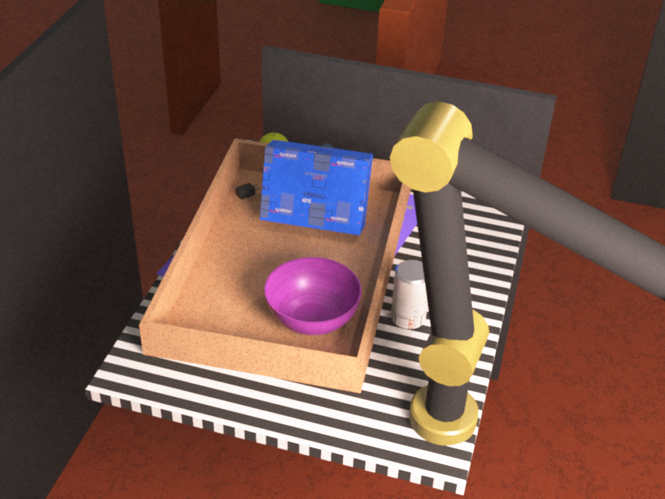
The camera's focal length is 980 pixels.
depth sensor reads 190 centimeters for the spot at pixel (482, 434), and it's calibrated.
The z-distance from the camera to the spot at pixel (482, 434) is 190 centimeters.
